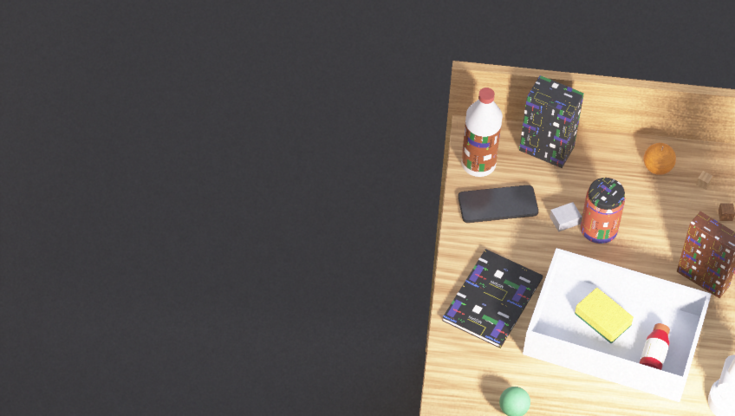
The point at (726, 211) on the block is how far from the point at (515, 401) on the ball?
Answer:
62 cm
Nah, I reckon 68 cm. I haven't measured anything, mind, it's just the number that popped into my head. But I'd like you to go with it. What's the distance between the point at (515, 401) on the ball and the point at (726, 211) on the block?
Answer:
62 cm
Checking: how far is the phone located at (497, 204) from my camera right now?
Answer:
383 cm
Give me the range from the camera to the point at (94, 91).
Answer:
516 cm
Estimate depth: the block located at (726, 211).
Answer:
381 cm
